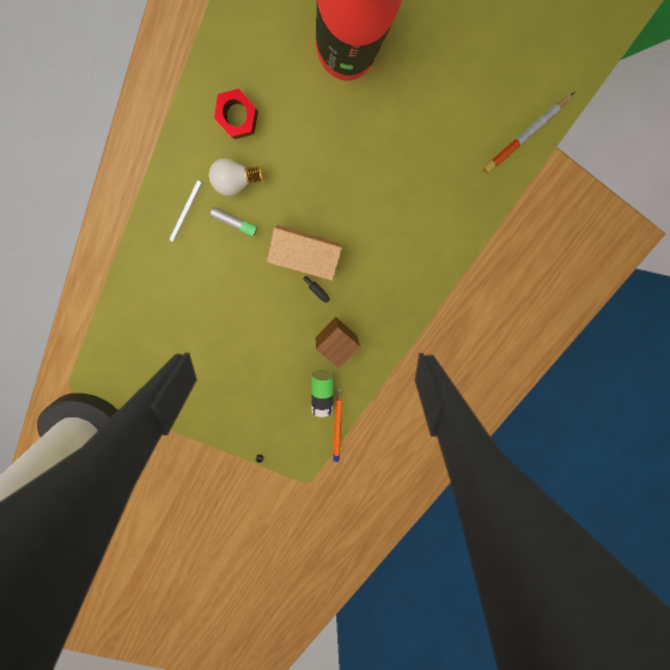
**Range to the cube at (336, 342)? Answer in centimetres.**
approx. 36.1cm

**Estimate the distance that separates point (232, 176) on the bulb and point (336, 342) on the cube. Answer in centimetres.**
approx. 18.4cm

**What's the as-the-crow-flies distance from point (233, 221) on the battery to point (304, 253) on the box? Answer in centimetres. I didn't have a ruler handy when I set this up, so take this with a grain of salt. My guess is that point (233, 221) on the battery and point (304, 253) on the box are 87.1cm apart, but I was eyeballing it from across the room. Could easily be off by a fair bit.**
approx. 7.7cm

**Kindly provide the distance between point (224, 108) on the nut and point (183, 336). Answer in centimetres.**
approx. 22.9cm

